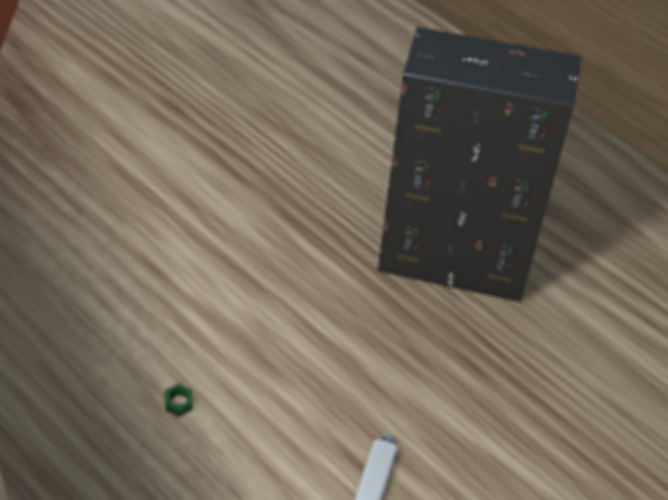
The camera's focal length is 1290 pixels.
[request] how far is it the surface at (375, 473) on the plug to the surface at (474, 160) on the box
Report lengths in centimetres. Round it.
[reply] 18
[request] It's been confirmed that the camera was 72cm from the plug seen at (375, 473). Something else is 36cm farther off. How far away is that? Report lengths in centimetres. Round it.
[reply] 108
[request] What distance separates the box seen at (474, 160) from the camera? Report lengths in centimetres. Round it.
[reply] 73
